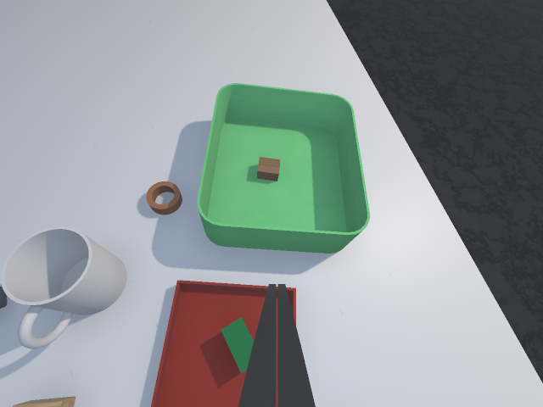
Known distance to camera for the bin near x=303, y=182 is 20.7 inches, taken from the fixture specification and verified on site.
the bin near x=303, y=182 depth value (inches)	20.7
